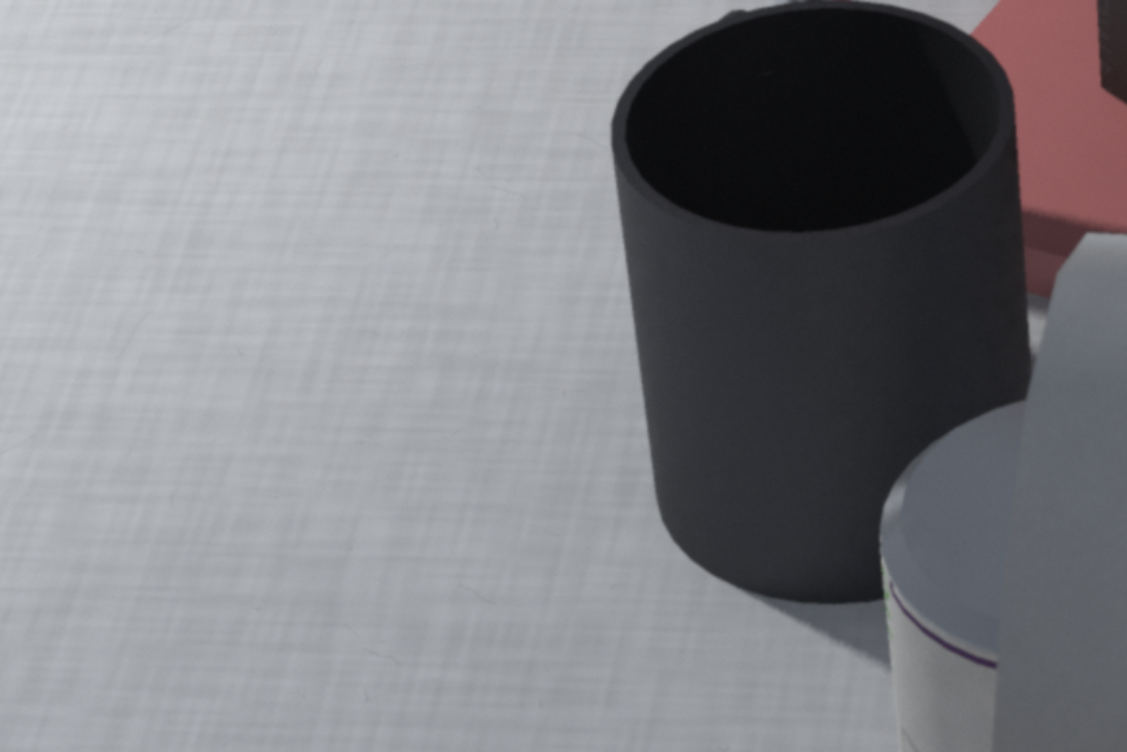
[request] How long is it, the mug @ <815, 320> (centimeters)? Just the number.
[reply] 12.8
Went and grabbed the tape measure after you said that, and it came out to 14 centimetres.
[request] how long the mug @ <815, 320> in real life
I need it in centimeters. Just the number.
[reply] 14
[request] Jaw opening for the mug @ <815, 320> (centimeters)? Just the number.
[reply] 8.9
